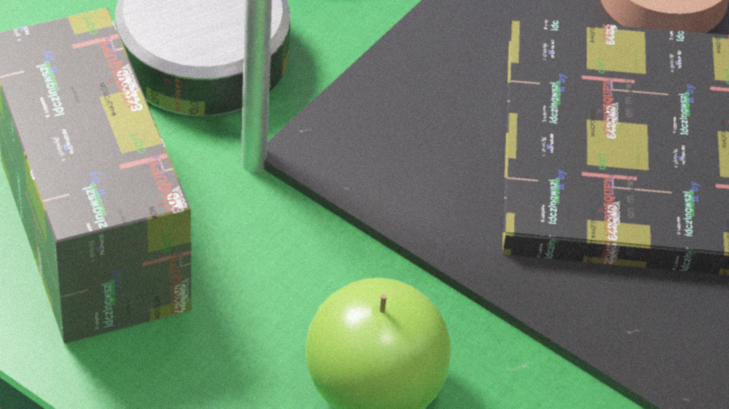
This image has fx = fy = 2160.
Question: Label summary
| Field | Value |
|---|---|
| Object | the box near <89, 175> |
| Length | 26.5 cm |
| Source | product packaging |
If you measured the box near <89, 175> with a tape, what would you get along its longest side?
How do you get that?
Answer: Actual size ≈ 26.5 cm (given)
So the length is 26.5 cm.
